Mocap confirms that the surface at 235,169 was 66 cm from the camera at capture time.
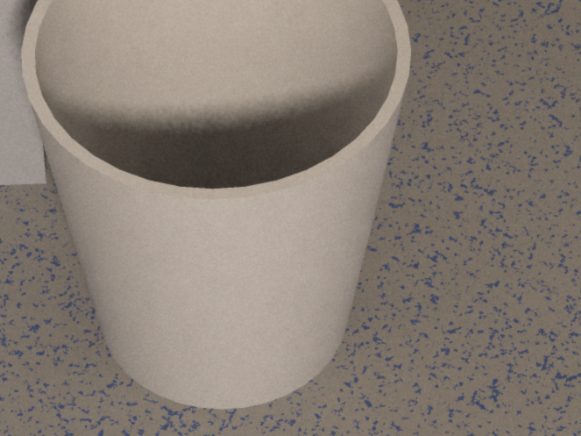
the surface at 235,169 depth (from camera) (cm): 66
